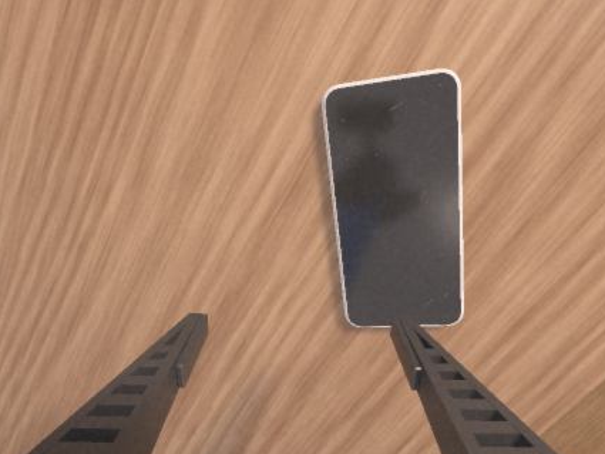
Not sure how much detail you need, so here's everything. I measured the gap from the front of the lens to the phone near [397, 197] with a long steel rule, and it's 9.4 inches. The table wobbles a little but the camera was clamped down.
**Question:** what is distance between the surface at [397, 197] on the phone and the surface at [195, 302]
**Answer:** around 7.8 inches

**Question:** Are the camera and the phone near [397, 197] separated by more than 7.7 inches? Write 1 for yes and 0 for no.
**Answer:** 1

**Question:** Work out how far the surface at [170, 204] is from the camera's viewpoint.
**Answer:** around 11.1 inches

